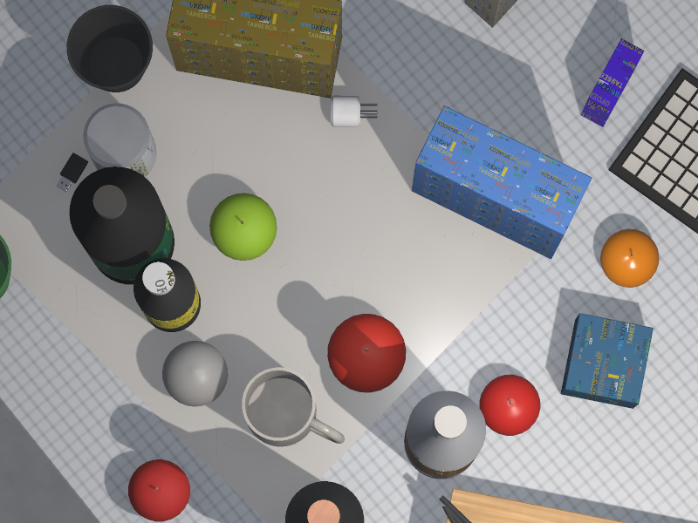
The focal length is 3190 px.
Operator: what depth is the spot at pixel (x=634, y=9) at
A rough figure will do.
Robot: 3.3 metres
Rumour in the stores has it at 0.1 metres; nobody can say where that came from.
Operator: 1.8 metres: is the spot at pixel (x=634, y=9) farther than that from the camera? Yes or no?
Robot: yes
